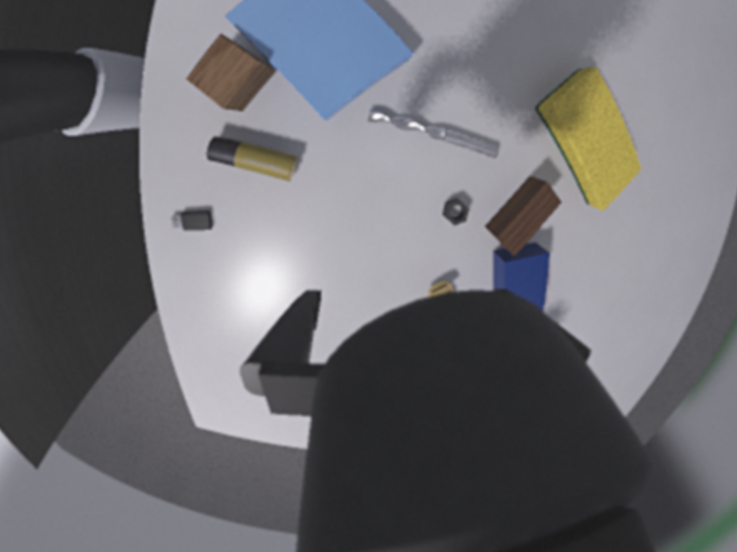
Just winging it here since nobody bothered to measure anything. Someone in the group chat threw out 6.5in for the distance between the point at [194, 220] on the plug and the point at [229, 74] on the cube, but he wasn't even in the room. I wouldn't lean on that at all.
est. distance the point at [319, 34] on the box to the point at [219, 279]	9in.
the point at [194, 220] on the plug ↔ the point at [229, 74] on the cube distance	5.1in.
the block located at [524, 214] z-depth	8.4in.
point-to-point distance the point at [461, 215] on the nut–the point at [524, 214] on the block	2.1in.
